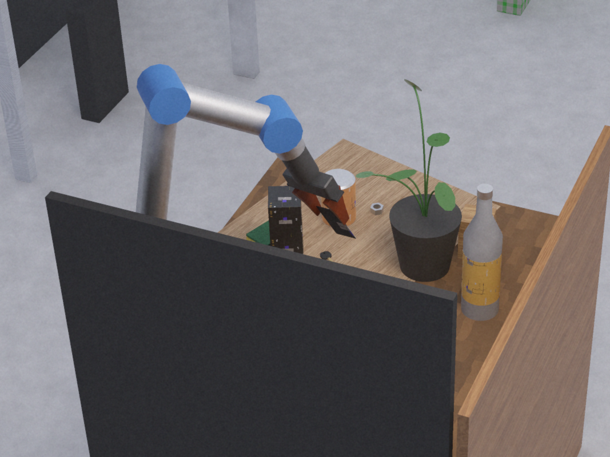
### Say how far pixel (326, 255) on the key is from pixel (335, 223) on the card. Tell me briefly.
roughly 0.32 m

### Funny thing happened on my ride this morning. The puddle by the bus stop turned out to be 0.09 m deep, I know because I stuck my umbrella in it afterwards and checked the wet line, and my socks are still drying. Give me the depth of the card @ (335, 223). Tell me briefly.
2.98 m, roughly.

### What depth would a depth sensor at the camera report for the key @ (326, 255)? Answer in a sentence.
It's about 3.29 m away.

